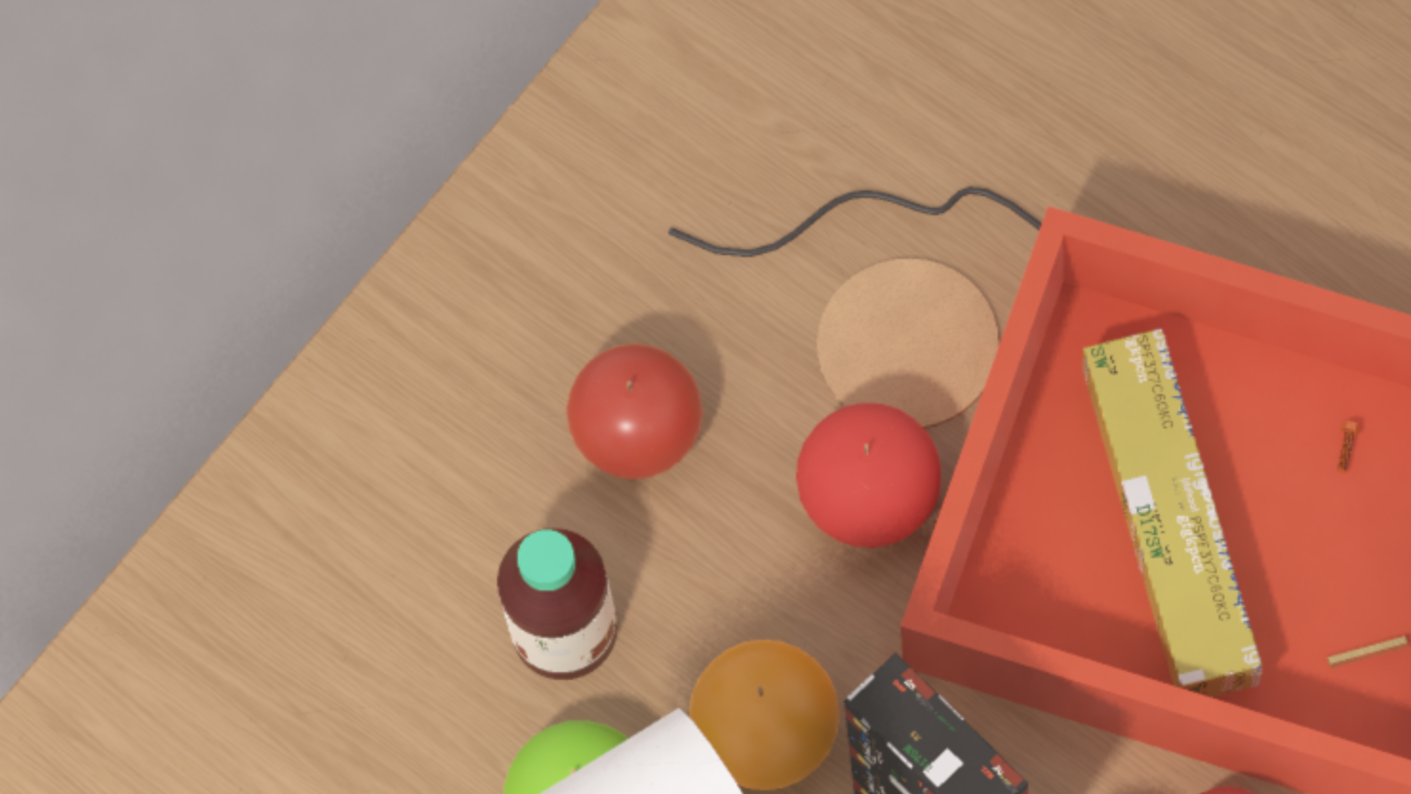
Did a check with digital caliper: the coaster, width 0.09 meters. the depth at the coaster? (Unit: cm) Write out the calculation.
True size ≈ 9.0 cm (given)
Endpoints: (823, 317), (993, 361)
Apparent size = √((993 − 823)² + (361 − 317)²) = 176 px
Focal length ≈ 5290 px
Depth = focal length × true size ÷ apparent size = 5290 × 9.0 ÷ 176 = 270.5 cm
